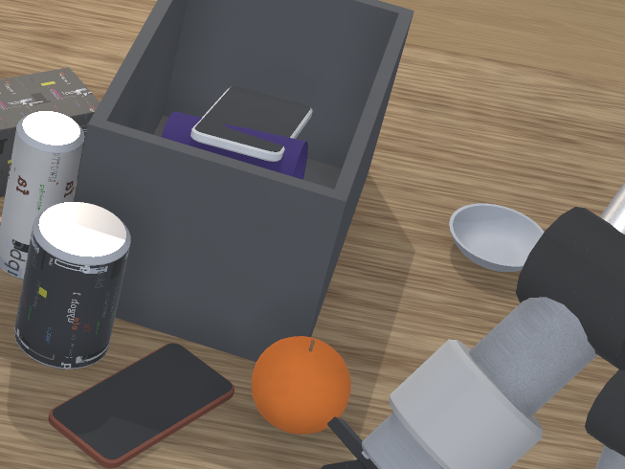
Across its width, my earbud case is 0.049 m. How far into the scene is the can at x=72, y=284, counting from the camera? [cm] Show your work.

Actual size: about 7.2 cm
Endpoints: (24, 276), (119, 295)
Size in the image = sqrt((119 - 24)^2 + (295 - 276)^2) = 97 px
Focal length: about 2200 px
Depth = focal length * actual size / size in the image = 2200 * 7.2 / 97 = 163.3 cm
